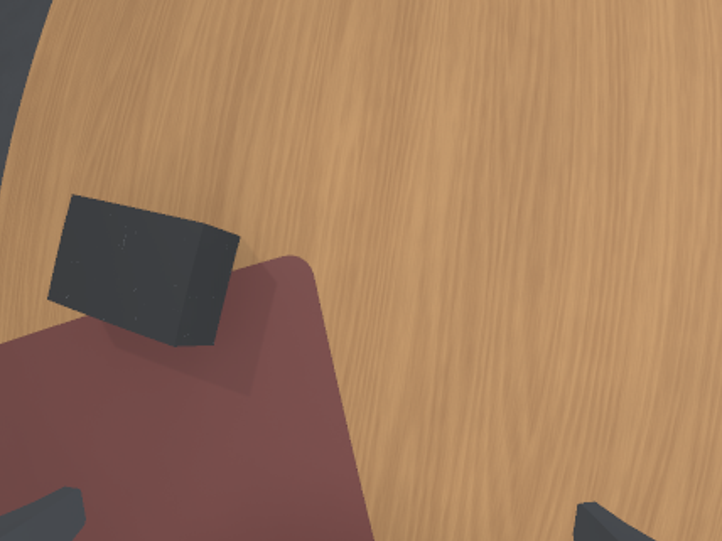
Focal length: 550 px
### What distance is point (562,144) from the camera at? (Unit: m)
0.152

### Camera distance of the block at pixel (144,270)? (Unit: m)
0.154

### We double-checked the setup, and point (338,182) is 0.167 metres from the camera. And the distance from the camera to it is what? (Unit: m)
0.167

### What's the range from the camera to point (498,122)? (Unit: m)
0.157

